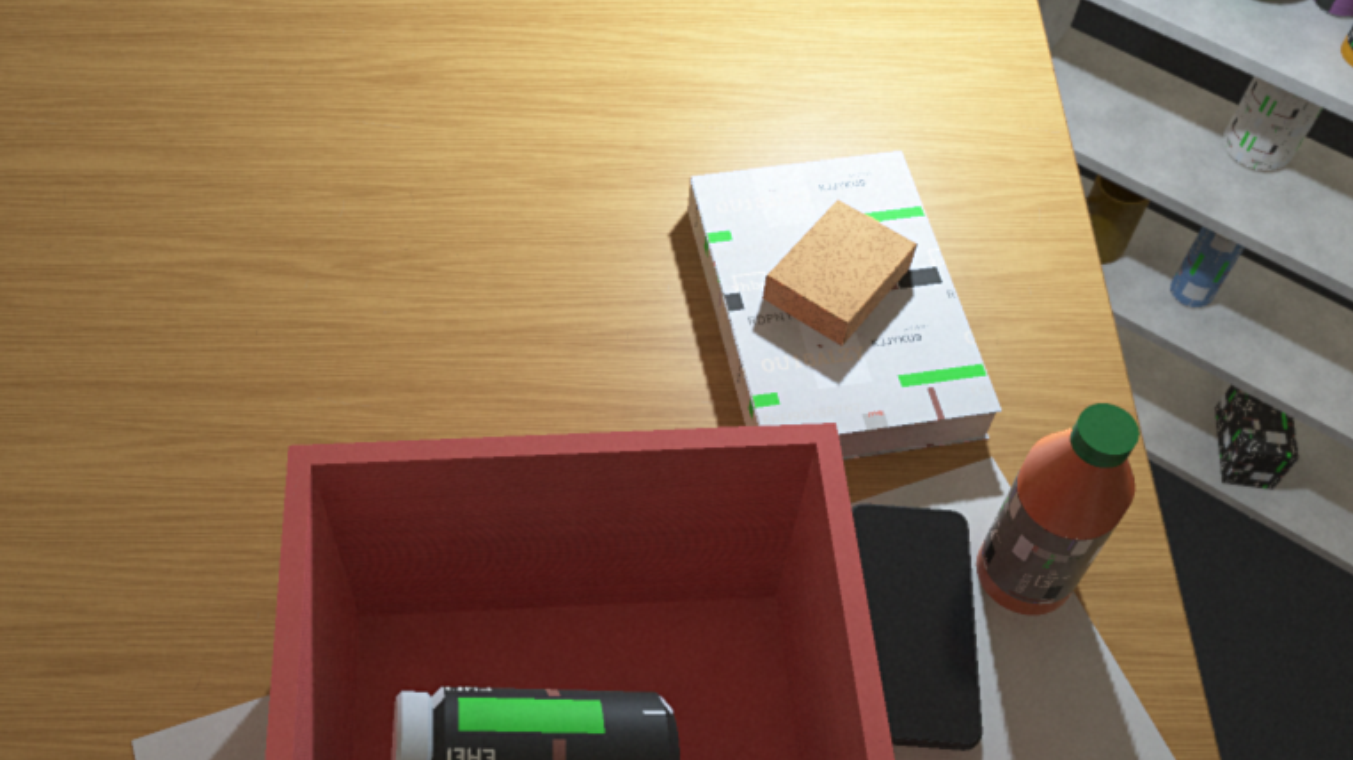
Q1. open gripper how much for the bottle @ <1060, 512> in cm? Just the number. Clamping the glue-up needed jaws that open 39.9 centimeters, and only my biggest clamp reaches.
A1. 5.6

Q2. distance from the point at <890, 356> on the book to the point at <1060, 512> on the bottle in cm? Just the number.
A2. 18.1

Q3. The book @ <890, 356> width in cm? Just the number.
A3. 15.2

